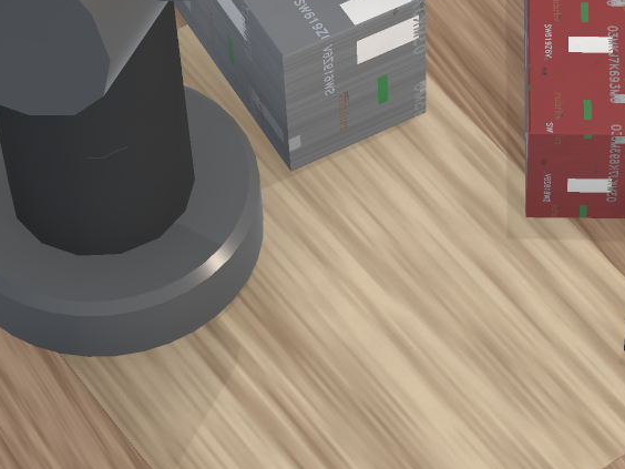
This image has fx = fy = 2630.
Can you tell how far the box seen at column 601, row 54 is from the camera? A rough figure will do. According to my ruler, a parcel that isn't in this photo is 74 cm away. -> 106 cm.
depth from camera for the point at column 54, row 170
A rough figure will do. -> 99 cm.
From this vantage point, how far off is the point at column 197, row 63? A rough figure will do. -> 114 cm.
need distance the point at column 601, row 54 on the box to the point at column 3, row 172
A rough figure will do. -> 24 cm.
